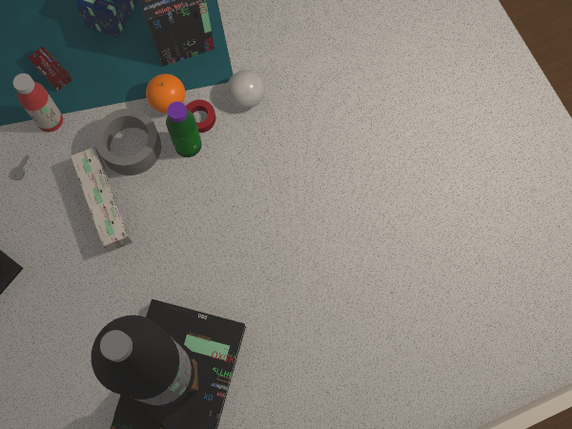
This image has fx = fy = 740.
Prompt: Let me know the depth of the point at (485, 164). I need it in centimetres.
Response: 128 centimeters.

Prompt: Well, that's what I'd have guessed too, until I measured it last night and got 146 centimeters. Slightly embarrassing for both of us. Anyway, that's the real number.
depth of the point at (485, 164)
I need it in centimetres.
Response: 146 centimeters.

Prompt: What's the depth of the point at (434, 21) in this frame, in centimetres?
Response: 156 centimeters.

